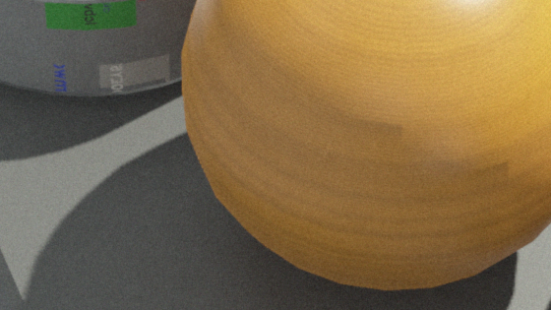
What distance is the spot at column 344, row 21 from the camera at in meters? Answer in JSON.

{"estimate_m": 0.352}

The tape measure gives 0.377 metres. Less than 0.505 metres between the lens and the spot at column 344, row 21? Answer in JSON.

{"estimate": true}

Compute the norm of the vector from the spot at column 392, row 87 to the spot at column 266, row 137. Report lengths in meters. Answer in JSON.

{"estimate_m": 0.026}

